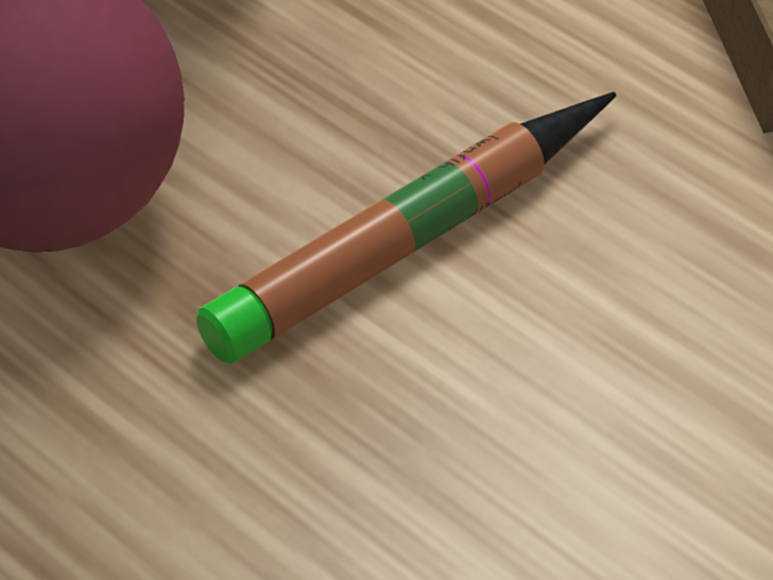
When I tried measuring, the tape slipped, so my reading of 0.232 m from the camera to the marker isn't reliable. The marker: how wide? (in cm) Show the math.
Depth ≈ 43.1 cm
Opposite edges: (394, 192), (426, 243)
Apparent size = √((426 - 394)² + (243 - 192)²) = 60 px
Focal length ≈ 2230 px
Actual size = depth × apparent size / focal length = 43.1 × 60 / 2230 = 1.2 cm
